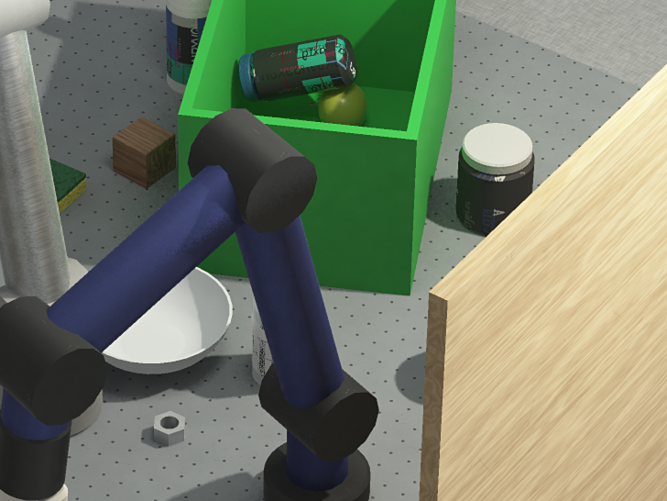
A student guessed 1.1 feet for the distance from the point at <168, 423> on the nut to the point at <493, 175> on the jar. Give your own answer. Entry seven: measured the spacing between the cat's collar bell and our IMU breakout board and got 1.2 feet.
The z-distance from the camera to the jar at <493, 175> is 13.2 feet.
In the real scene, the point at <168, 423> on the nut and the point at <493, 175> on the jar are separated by 1.6 feet, point to point.
